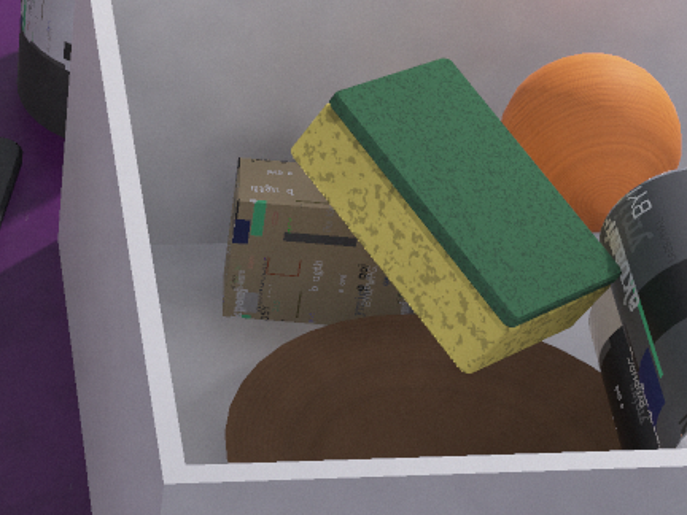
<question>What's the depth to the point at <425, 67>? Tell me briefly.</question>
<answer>It's about 104.2 centimeters away.</answer>
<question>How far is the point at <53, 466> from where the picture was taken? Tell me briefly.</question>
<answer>I'd say 111.8 centimeters.</answer>
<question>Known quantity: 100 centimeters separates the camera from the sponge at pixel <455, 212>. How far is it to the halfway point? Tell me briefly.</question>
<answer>Going by the figure you gave, it's 50 centimeters.</answer>
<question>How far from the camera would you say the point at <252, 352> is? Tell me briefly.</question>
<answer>That's 118 centimeters.</answer>
